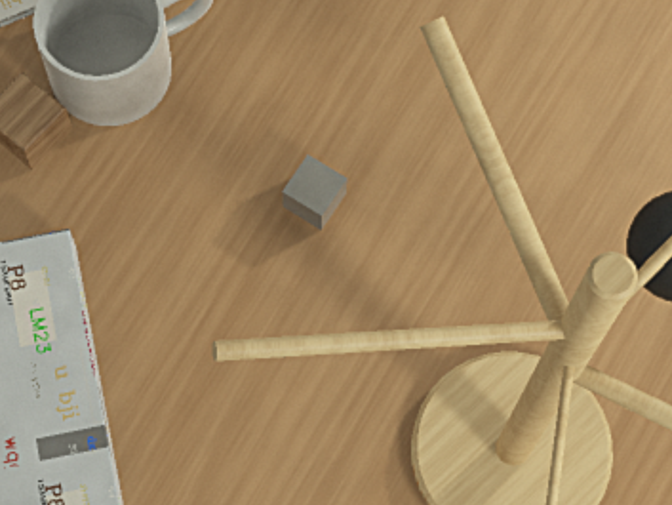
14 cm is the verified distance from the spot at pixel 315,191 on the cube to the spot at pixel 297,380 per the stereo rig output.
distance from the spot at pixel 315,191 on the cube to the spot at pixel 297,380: 14 cm
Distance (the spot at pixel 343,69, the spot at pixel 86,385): 32.5 cm
